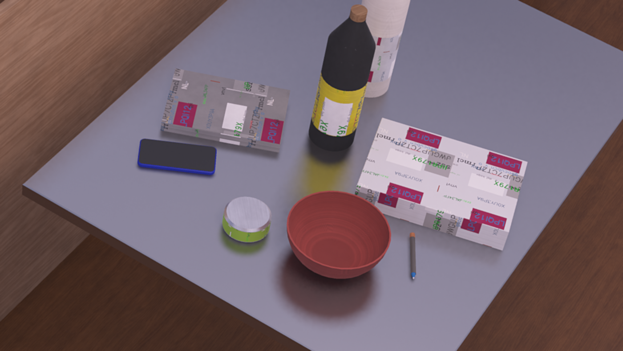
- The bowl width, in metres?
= 0.18
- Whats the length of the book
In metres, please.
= 0.22
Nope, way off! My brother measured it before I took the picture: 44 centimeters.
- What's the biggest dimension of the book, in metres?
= 0.44
